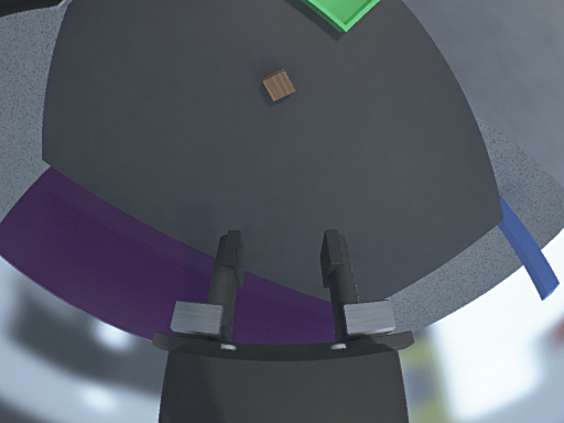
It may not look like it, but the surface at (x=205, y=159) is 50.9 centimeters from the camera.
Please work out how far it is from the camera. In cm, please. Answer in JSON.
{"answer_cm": 50.9}
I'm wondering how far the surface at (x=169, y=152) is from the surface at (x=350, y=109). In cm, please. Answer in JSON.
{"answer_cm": 42.2}
